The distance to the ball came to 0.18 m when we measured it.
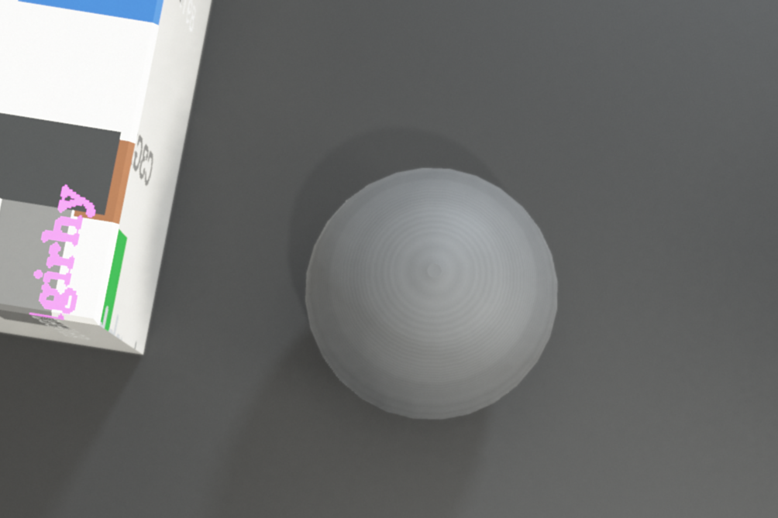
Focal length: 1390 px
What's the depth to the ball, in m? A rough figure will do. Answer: 0.18 m
